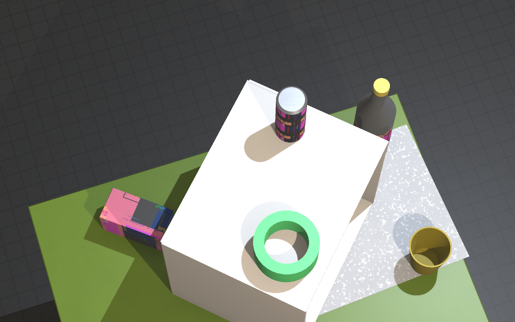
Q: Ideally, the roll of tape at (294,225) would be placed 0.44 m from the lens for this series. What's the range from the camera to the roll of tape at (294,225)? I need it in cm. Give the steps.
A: Real size ~ 11.2 cm
Edges: (253, 246), (319, 246)
Size in pixels = 319 - 253 = 66 px
Focal length ~ 1320 px
Distance from the camera = focal length * real size / size in pixels = 1320 * 11.2 / 66 = 224.0 cm
